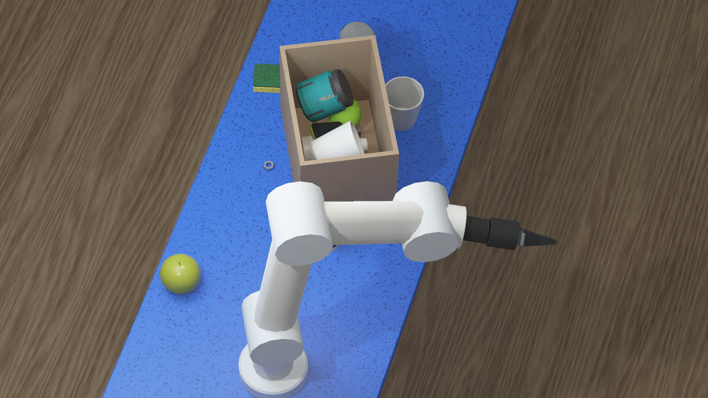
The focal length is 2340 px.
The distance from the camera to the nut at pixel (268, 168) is 4.92 m.
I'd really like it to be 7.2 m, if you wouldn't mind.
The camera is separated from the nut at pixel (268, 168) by 4.92 m.
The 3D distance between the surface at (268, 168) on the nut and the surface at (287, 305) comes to 0.6 m.
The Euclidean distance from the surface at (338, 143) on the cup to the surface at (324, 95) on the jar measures 0.13 m.
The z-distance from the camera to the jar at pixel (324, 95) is 4.83 m.
